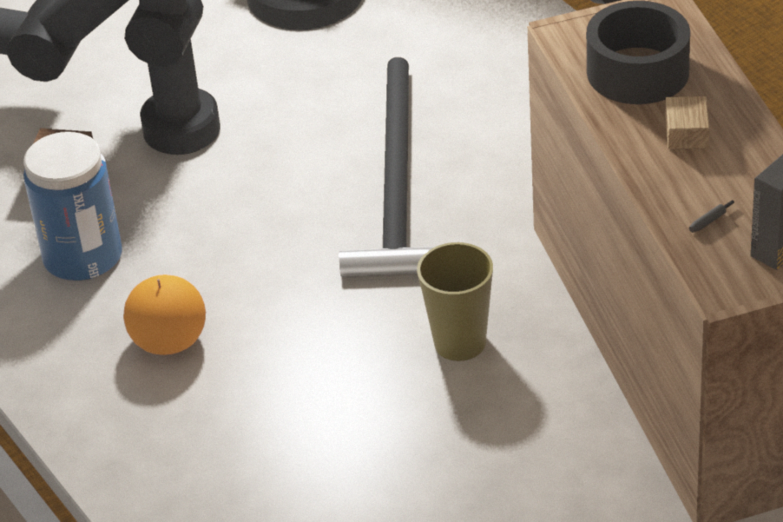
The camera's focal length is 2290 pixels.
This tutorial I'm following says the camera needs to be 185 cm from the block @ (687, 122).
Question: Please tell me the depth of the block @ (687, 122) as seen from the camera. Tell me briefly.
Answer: 207 cm or so.

